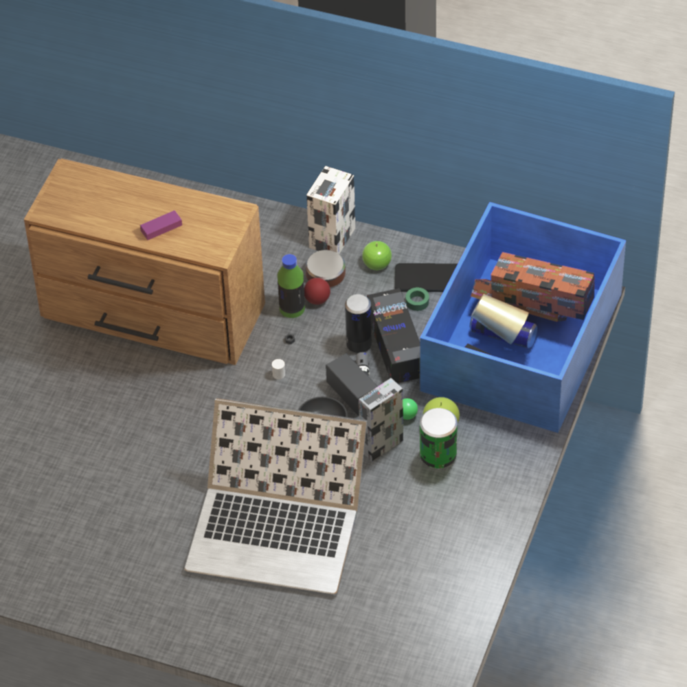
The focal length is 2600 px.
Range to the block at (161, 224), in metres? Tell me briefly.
Depth: 5.23 meters.
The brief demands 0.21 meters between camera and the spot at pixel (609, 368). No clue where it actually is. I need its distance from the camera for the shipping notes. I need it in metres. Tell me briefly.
That's 6.15 meters.
